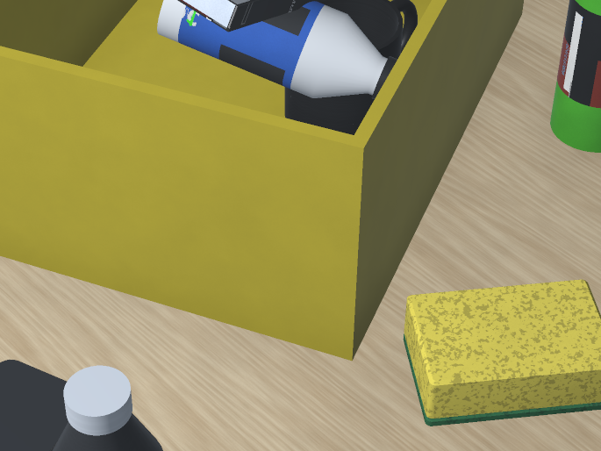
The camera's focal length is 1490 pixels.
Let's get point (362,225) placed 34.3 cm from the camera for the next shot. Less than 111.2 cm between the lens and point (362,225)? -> yes
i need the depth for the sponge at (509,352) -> about 87.2 cm
